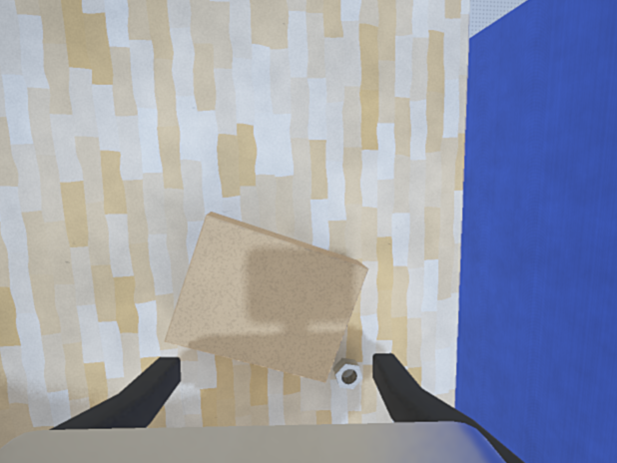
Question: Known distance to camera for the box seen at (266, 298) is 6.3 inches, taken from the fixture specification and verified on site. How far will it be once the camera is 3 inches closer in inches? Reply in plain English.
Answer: It works out to 3.3 inches.

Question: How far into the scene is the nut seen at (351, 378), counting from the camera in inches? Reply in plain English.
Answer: The camera is 7.5 inches from the nut seen at (351, 378).

